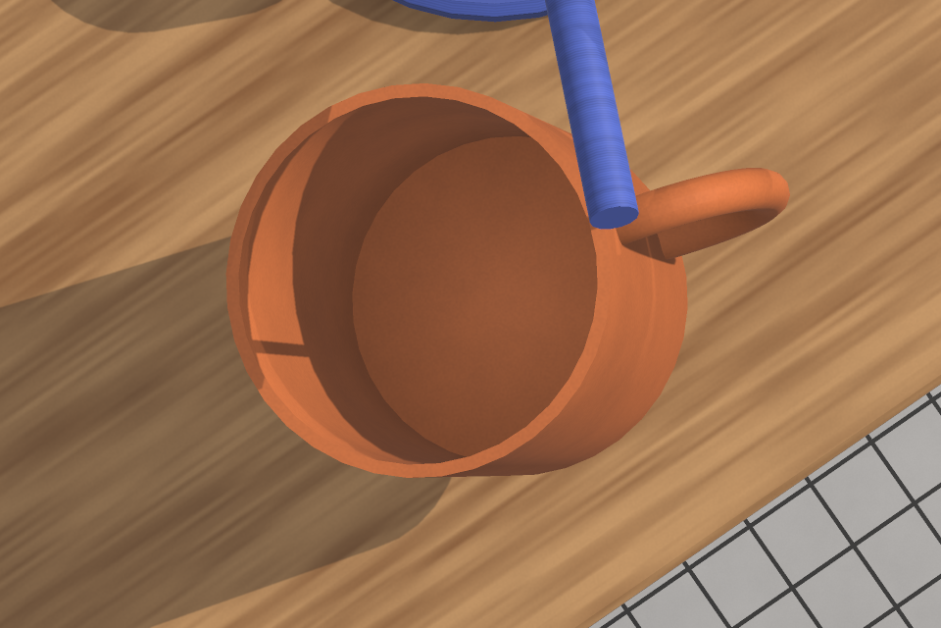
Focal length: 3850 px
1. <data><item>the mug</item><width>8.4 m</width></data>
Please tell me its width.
8.4 m can't be right. It looks like about 8.4 cm.
